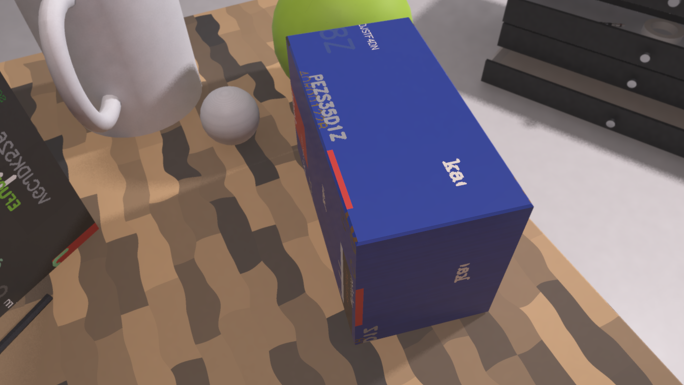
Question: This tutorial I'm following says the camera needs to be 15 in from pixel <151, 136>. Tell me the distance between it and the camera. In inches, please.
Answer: 11.7 in.

